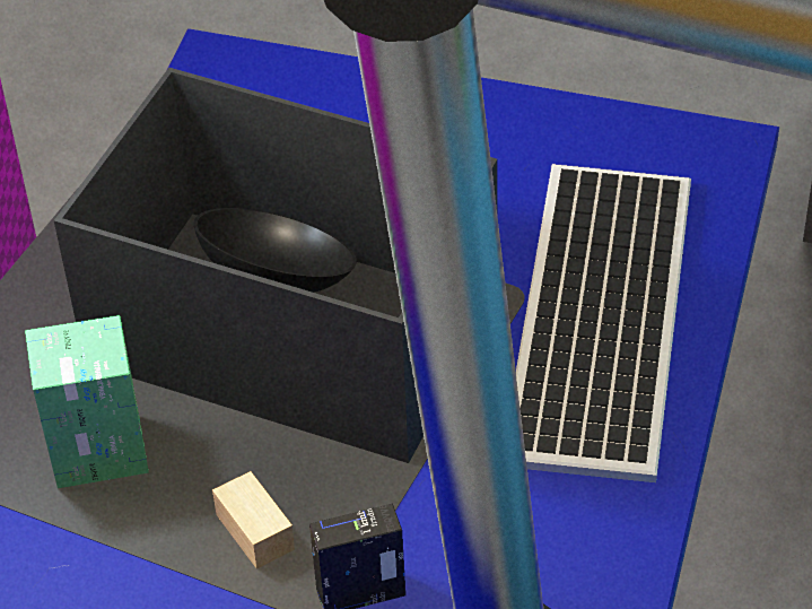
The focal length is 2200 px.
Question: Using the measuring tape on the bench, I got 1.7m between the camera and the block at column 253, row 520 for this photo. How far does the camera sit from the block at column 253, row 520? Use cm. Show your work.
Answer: Depth ~ 170.0 cm (given)
So the depth is 170.0 cm.
